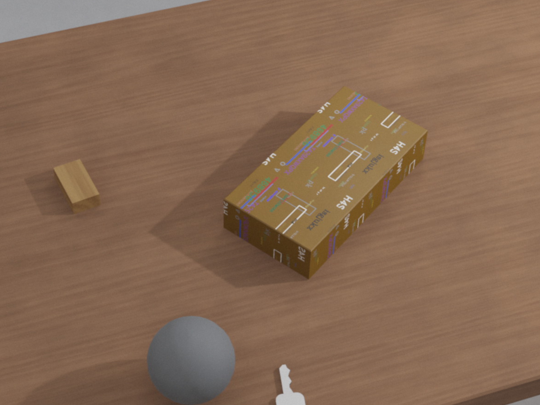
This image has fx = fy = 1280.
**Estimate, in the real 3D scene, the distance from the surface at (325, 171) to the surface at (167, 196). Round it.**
6 inches

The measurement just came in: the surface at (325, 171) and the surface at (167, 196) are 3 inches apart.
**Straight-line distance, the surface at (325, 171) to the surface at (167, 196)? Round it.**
3 inches

